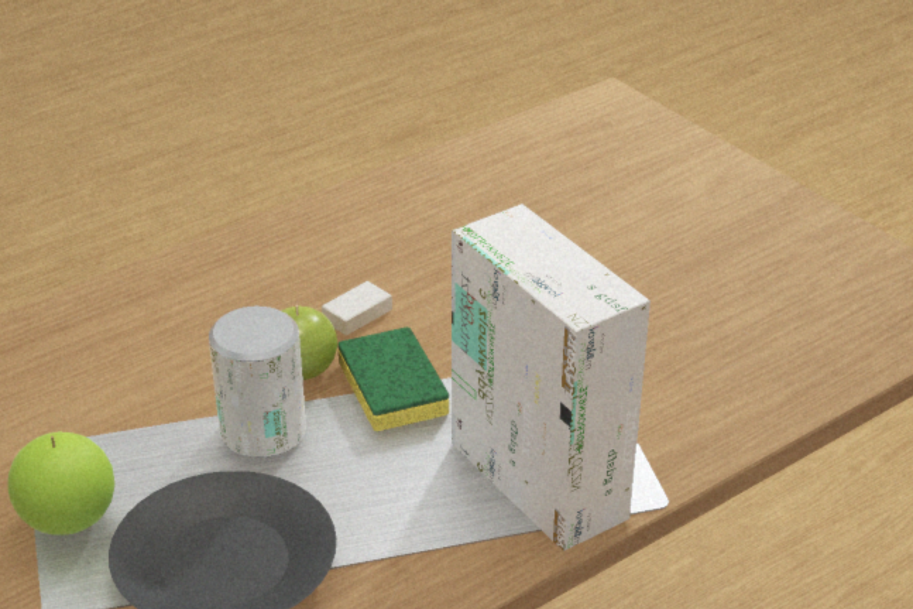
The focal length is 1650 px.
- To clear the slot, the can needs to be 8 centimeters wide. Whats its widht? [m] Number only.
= 0.07
